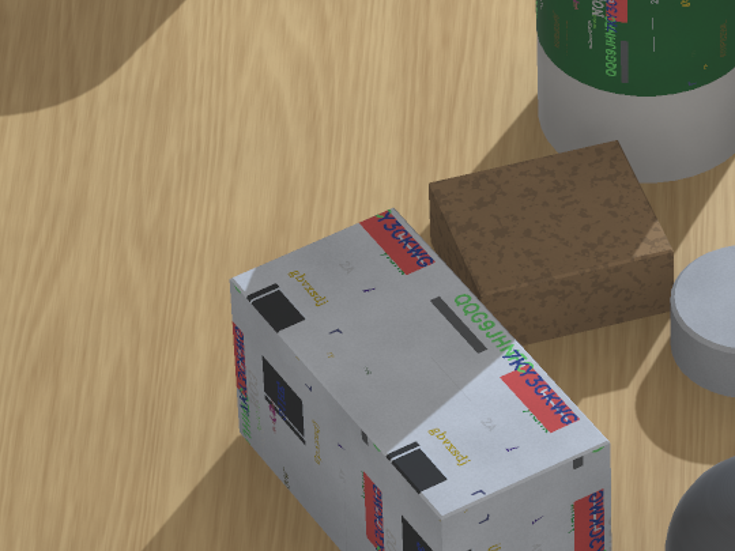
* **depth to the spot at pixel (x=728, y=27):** 2.17 meters
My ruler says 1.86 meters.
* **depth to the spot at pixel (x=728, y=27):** 1.86 meters
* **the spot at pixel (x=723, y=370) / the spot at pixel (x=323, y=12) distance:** 0.21 meters
